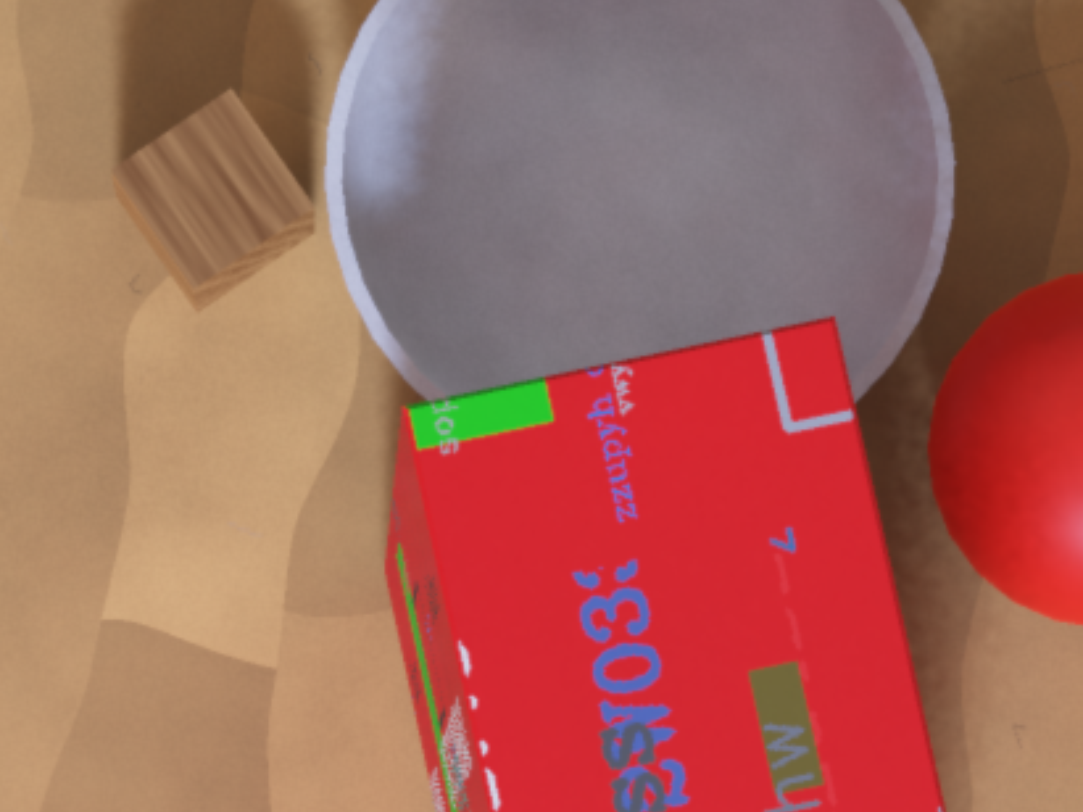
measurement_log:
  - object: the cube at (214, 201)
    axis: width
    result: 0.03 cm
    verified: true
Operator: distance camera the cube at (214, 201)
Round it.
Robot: That's 0.9 m.
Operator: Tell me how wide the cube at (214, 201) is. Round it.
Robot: It looks closer to 0.03 m, so I'd double-check that 0.03 cm.
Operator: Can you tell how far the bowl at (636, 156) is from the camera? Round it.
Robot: It's roughly 0.93 m from the lens.
